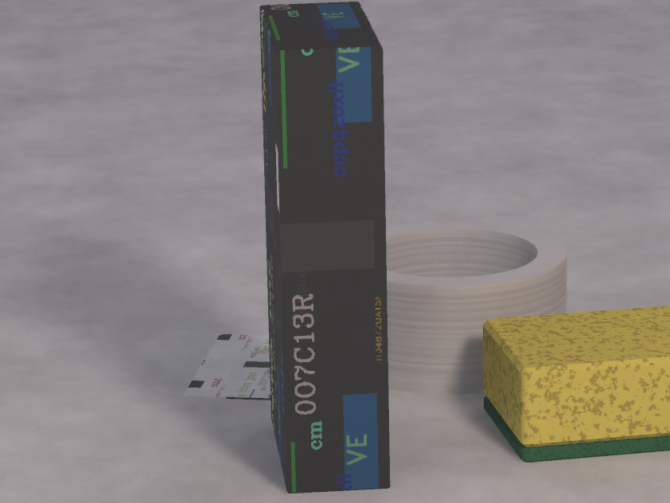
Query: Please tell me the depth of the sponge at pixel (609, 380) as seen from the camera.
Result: 117.2 centimeters.
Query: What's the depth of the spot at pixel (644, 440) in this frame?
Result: 118.3 centimeters.
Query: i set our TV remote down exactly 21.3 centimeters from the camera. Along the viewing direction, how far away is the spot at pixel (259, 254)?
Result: 146.8 centimeters.
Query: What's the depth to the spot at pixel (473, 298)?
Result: 124.6 centimeters.
